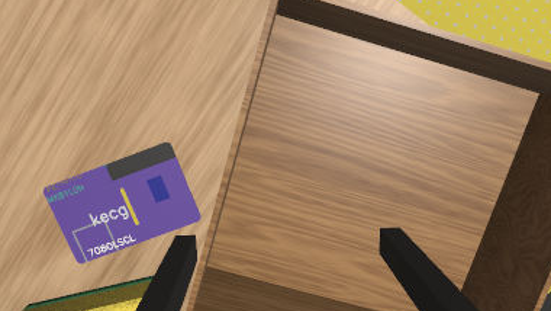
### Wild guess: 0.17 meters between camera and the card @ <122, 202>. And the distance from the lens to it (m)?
0.226 metres

